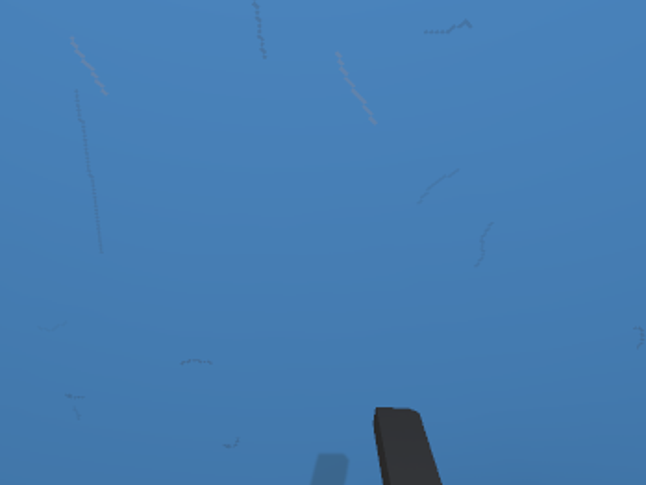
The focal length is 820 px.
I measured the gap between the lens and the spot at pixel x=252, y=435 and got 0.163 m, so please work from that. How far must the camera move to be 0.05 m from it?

0.113 m.

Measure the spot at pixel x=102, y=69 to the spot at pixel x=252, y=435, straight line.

Around 0.082 m.

